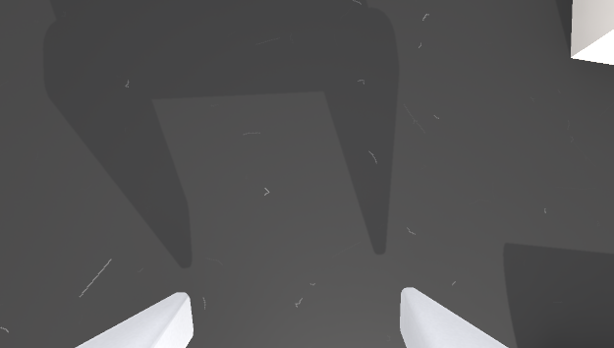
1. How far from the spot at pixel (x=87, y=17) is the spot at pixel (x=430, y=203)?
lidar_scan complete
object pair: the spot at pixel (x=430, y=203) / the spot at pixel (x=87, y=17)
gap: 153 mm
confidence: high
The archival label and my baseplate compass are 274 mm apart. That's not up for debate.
It's 153 mm, as stated.
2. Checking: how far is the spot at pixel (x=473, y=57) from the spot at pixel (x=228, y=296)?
Straight line: 133 mm.
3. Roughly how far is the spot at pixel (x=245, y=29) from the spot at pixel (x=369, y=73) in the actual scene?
53 mm
